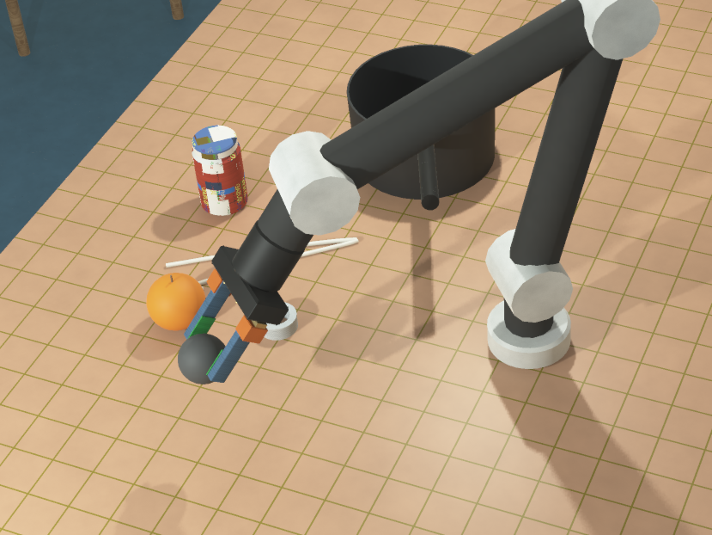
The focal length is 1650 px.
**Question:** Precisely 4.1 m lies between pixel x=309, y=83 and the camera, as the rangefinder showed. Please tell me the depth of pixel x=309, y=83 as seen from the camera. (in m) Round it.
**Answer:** It's 4.1 m away.

